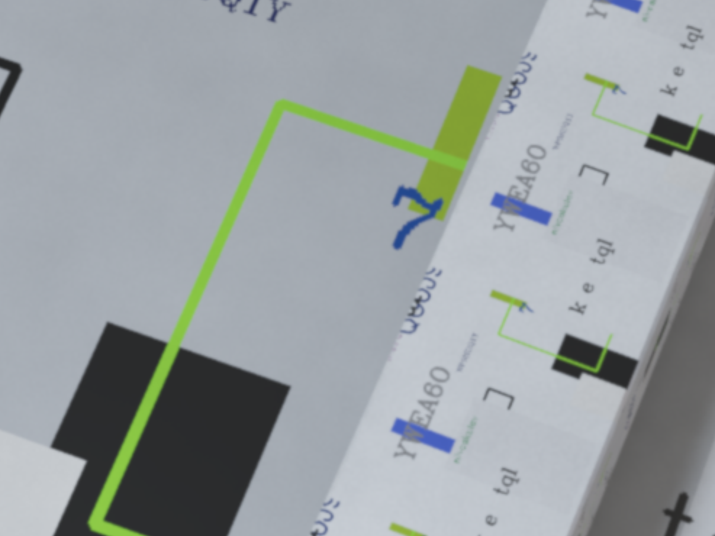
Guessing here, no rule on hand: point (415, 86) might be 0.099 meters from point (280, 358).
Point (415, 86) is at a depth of 0.617 meters.
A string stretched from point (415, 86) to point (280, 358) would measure 0.069 meters.
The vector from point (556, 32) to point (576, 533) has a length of 0.102 meters.
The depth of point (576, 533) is 0.543 meters.
